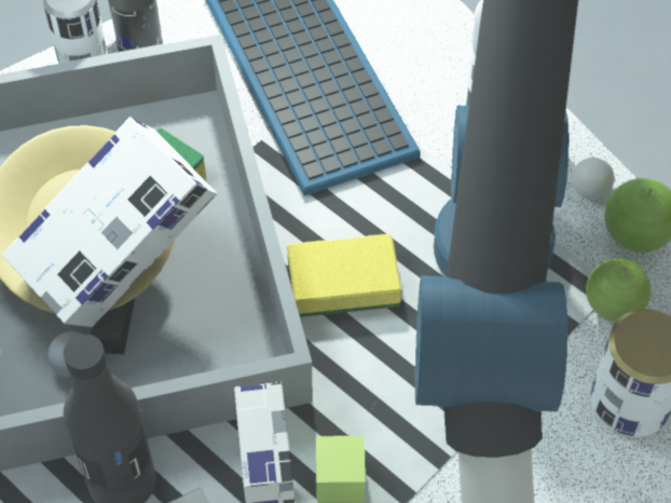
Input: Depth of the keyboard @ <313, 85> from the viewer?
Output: Somewhere near 145.9 cm.
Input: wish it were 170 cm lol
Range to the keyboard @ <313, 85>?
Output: 145.9 cm or so.
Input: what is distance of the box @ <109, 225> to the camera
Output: 121.5 cm from the camera.
